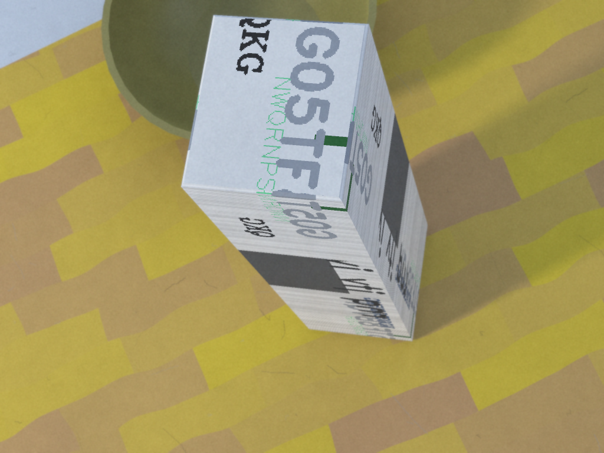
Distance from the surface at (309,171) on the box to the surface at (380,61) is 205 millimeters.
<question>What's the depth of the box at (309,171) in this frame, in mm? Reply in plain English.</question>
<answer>The camera is 274 millimeters from the box at (309,171).</answer>
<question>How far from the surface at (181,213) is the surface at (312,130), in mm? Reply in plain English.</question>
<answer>197 millimeters</answer>
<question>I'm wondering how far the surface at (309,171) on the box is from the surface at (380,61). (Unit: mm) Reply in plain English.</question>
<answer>It comes to 205 millimeters.</answer>
